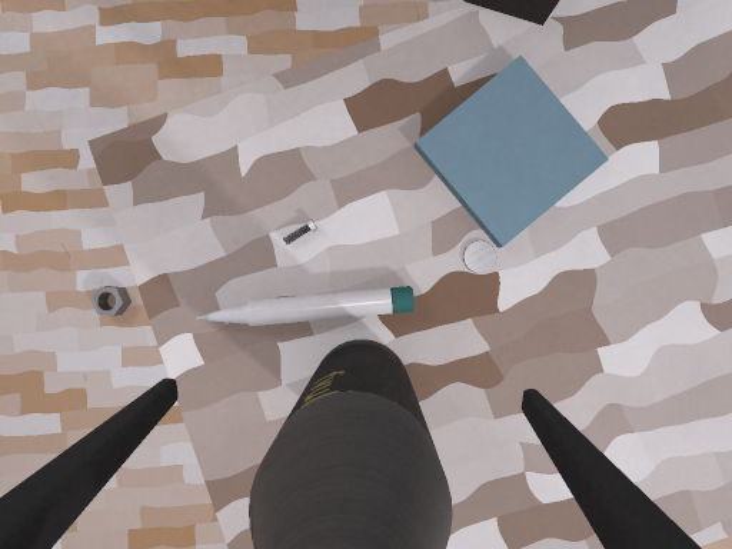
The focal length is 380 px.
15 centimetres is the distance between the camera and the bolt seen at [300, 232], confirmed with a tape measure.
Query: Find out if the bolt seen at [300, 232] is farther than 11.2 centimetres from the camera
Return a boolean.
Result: True
